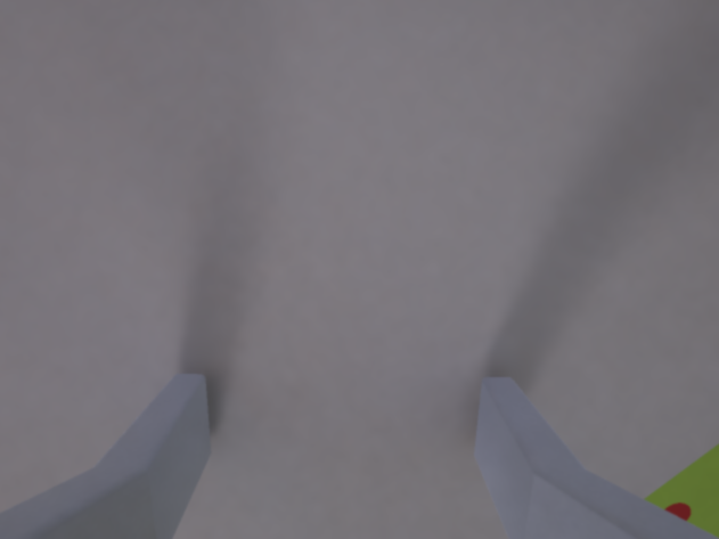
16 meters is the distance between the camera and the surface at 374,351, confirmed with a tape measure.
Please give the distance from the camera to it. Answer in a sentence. Roughly 0.103 meters. The 16 meters figure must have the wrong number or unit.
